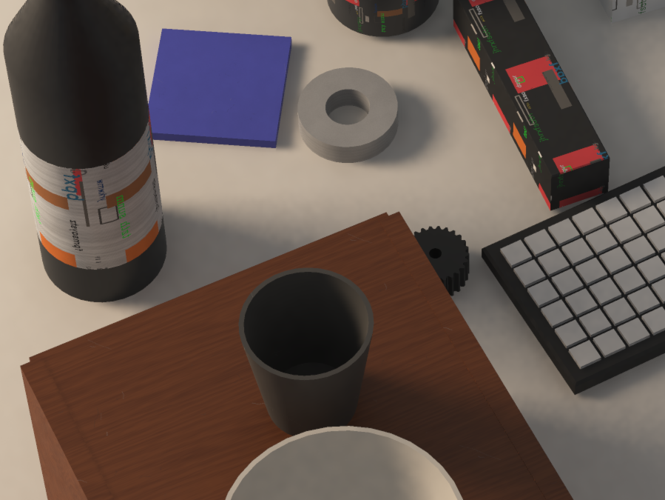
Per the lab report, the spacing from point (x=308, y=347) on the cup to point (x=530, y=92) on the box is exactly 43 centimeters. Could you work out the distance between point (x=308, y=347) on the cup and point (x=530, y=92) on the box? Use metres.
0.43 m
